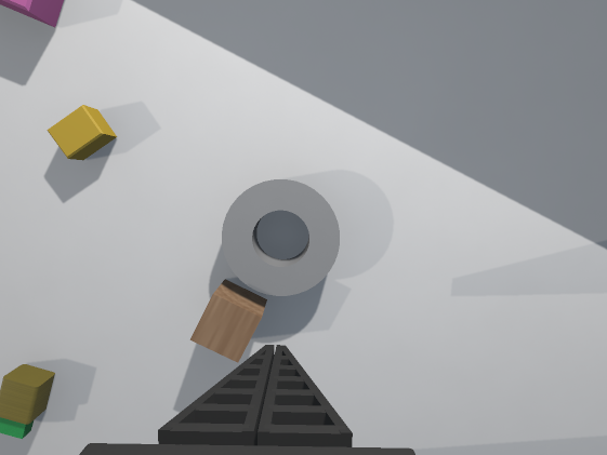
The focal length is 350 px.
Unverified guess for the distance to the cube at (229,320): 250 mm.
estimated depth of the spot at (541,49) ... 202 mm.
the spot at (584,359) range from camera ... 227 mm.
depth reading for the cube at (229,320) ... 193 mm.
